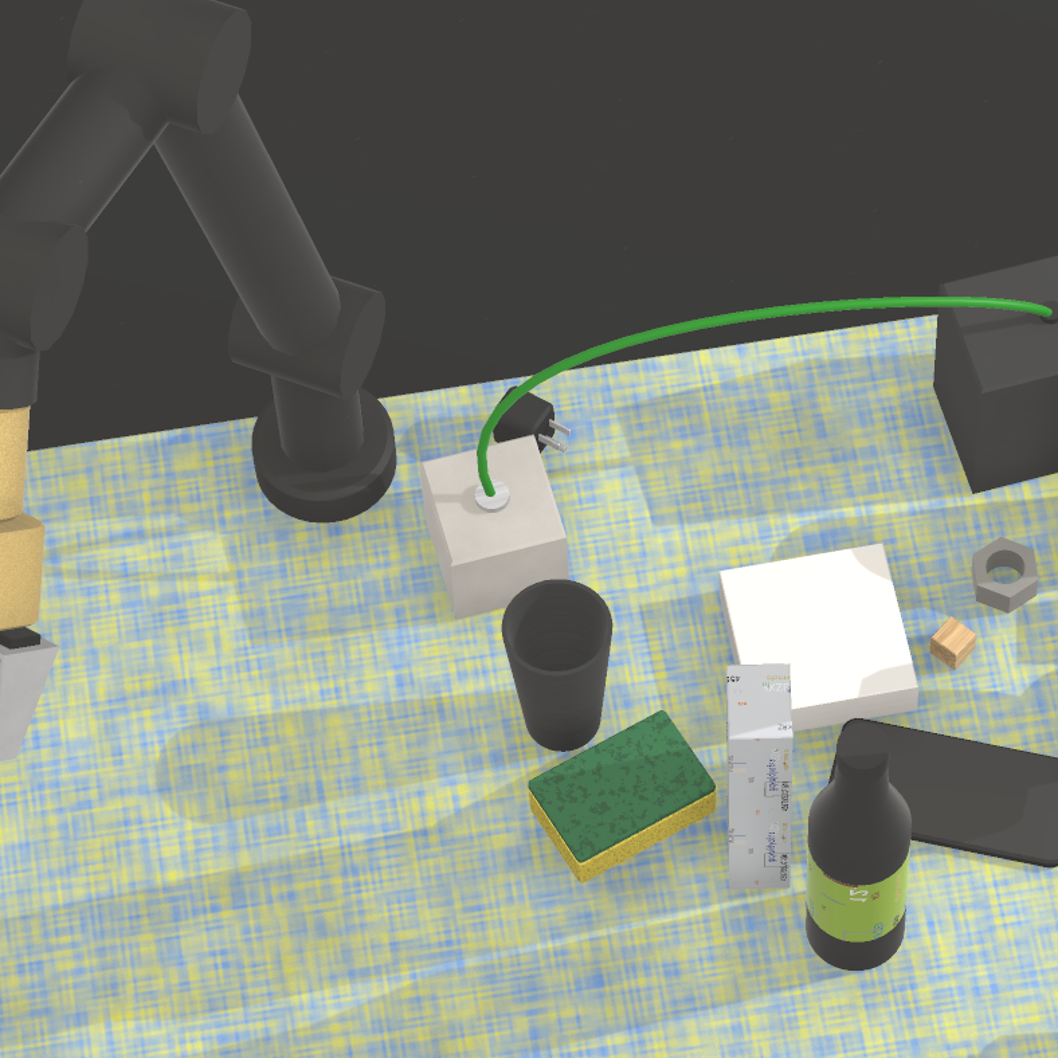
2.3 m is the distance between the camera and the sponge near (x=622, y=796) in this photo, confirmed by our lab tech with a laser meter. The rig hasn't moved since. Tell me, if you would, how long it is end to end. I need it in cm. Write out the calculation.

Distance from the camera ~ 230.0 cm (given)
Endpoints: (548, 836), (696, 755)
Size in the image = sqrt((696 - 548)**2 + (836 - 755)**2) = 169 px
Focal length ~ 4950 px
Physical size = distance from the camera * size in the image / focal length = 230.0 * 169 / 4950 = 7.9 cm
